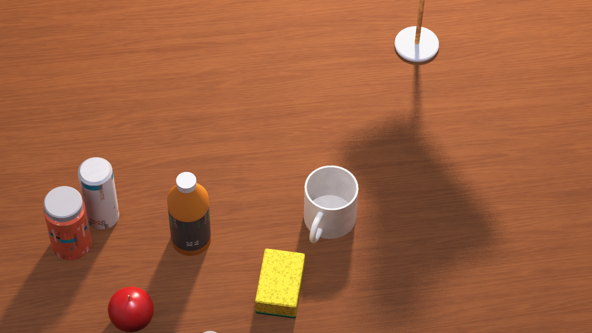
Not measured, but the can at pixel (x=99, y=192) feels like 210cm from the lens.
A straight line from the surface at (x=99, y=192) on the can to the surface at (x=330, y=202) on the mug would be 38cm long.
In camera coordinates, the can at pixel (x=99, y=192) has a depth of 234cm.
